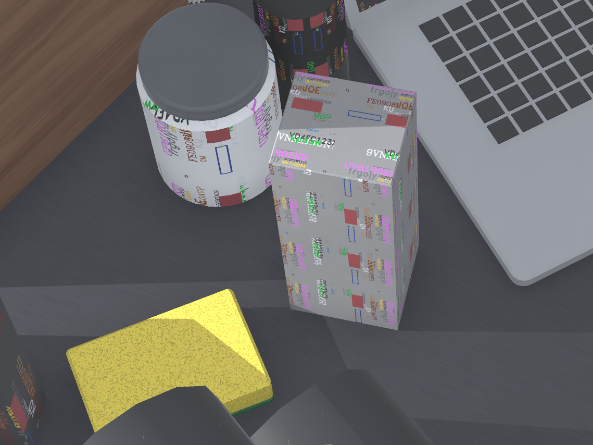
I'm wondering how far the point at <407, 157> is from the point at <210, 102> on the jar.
14 cm

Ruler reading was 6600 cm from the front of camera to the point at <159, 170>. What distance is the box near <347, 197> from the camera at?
106.9 cm

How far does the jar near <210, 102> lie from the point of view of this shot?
115.7 cm

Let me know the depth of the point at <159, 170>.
6600 cm can't be right. It looks like about 127 cm.

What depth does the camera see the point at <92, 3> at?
121.3 cm

